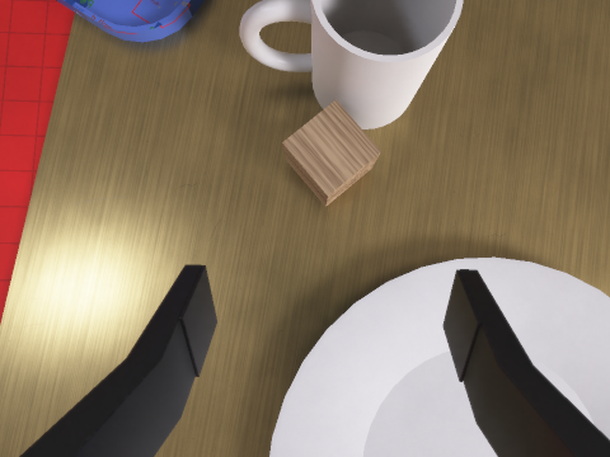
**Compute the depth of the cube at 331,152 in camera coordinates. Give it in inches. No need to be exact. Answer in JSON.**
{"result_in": 8}

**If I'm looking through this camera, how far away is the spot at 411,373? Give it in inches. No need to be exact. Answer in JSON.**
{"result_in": 9}

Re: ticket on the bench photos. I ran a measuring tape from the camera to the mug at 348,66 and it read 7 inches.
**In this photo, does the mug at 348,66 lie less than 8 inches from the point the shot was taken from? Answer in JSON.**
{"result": true}

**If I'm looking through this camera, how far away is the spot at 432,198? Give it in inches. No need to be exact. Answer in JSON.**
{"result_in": 10}

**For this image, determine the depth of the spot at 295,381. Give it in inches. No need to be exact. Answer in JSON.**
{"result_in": 9}

